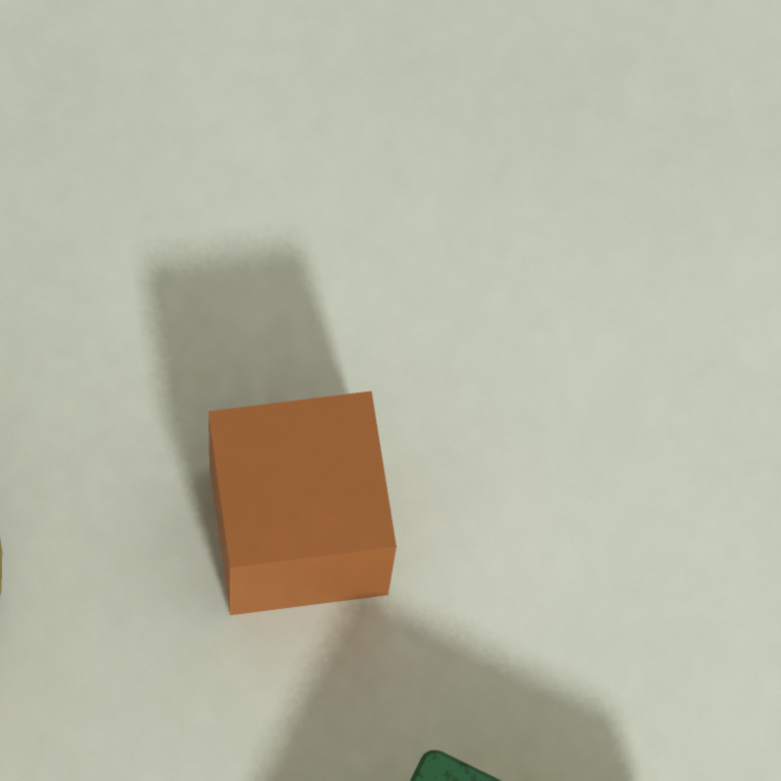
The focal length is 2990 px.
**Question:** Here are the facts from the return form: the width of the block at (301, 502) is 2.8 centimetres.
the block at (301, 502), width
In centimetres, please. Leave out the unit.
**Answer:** 2.8

